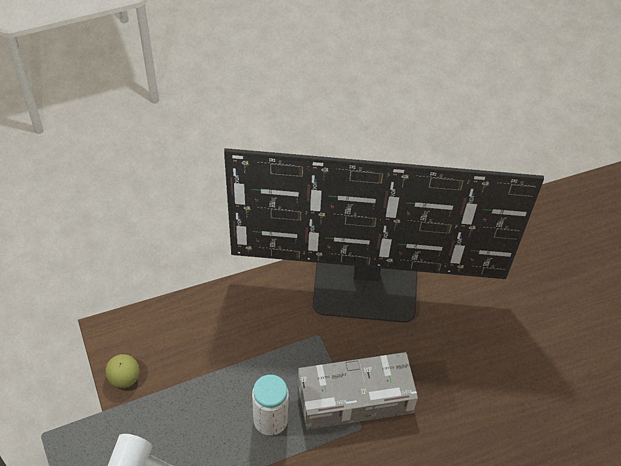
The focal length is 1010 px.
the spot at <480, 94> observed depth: 3.35 m.
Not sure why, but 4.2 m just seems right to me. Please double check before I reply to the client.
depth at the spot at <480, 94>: 3.35 m.
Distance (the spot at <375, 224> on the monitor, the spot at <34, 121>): 1.57 m.
